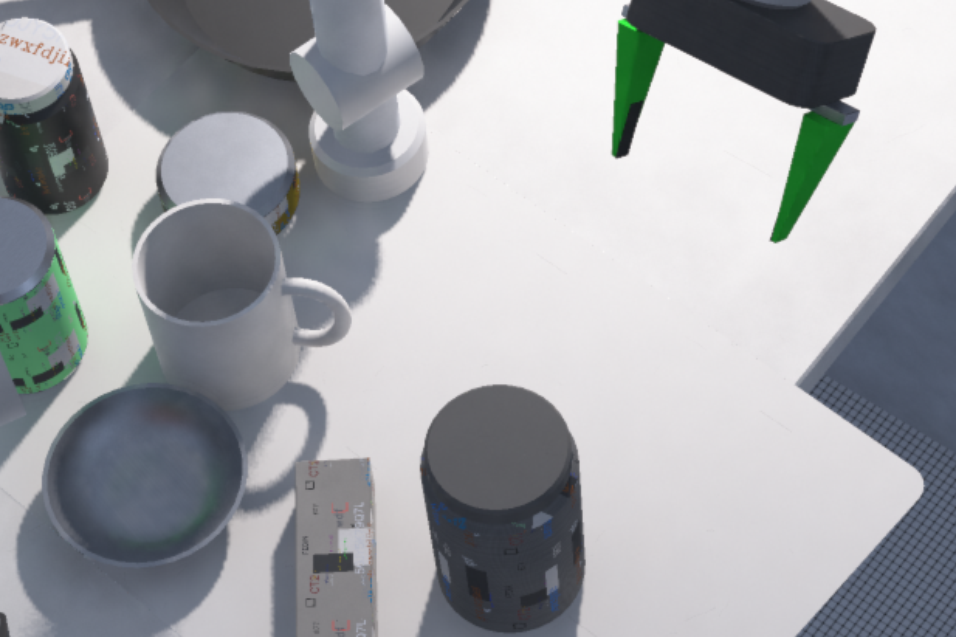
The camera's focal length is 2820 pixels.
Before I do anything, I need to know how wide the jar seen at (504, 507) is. roughly 0.08 m
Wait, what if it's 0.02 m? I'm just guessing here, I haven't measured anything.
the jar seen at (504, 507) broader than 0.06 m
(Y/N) Y
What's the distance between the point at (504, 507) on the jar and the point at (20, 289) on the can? roughly 0.32 m
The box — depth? roughly 1.55 m
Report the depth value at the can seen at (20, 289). roughly 1.58 m
